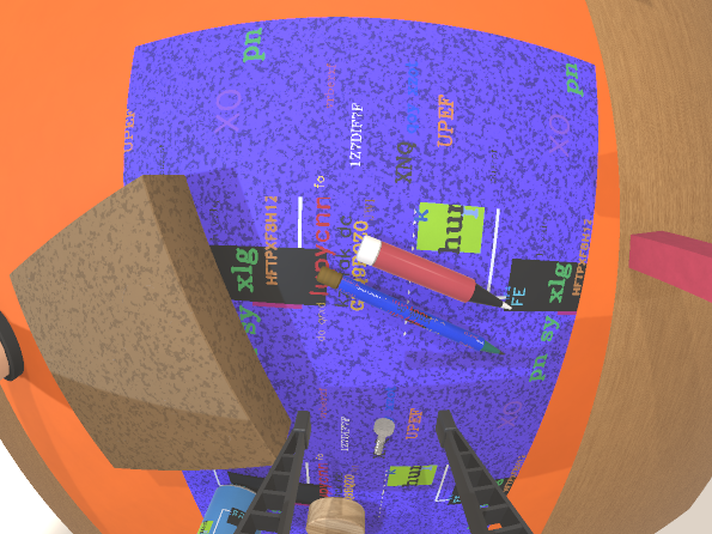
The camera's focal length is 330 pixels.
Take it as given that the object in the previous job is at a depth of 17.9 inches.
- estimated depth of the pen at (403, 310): 7.3 inches.
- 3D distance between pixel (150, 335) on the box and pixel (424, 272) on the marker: 6.2 inches.
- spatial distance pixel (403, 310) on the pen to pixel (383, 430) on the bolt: 3.5 inches.
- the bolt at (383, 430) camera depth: 8 inches.
